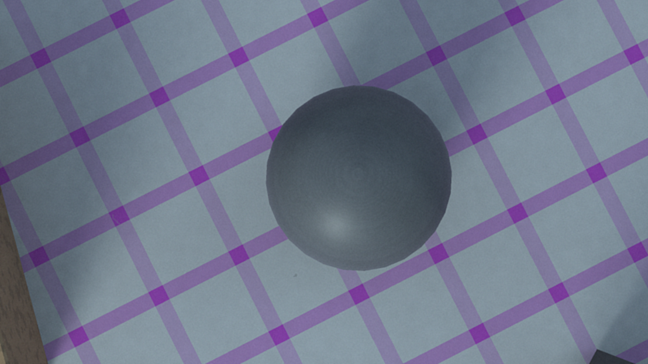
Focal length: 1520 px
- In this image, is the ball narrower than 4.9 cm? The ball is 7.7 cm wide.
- no
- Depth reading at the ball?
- 60.5 cm
